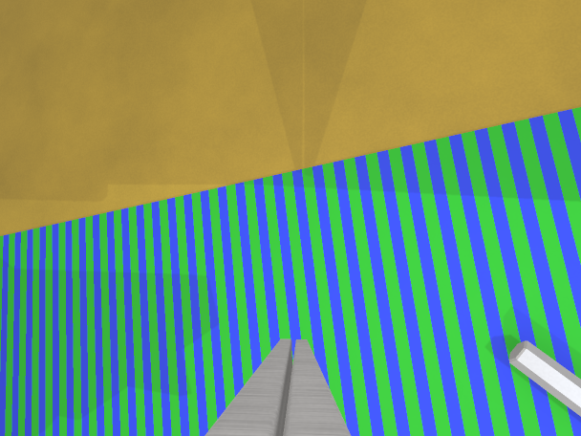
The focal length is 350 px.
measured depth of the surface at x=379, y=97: 141 millimetres
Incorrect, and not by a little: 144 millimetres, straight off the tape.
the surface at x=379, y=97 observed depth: 144 millimetres
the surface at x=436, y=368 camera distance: 121 millimetres
